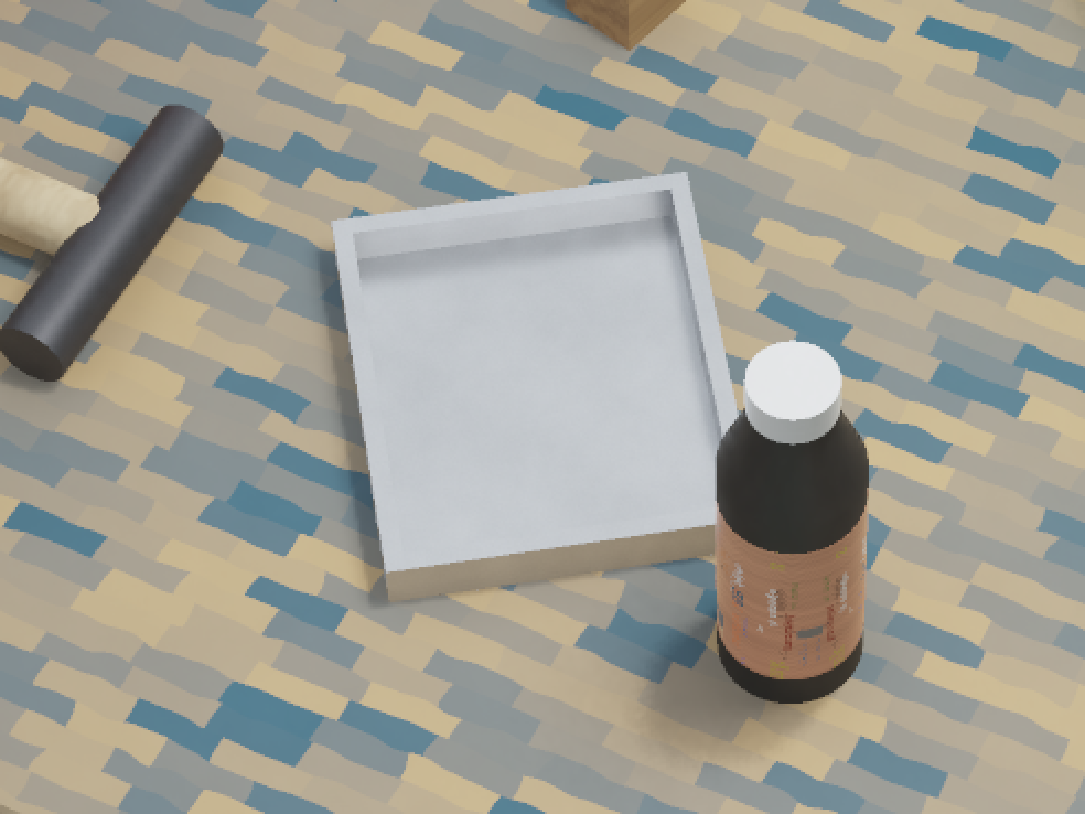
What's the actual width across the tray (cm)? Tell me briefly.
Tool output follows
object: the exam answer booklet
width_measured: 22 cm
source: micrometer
I'd estimate 13 cm.
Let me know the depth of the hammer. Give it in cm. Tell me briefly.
The camera is 176 cm from the hammer.
